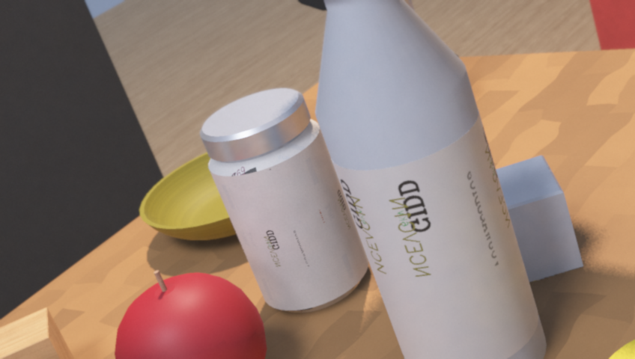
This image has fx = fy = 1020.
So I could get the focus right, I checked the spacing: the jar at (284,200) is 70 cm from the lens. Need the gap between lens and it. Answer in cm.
70 cm, as you mentioned.
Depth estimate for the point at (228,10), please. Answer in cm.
679 cm from the camera.
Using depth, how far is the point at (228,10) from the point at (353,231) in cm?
I get 618 cm.
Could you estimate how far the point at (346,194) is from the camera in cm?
Depth: 57 cm.
